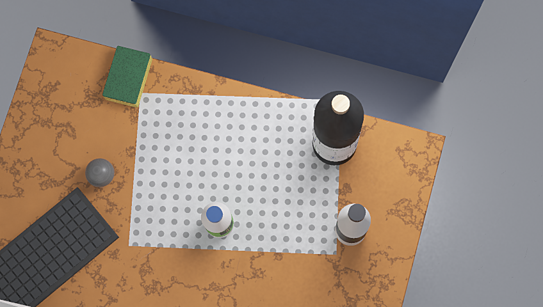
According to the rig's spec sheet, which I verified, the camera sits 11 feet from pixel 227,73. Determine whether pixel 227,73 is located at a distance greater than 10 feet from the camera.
yes
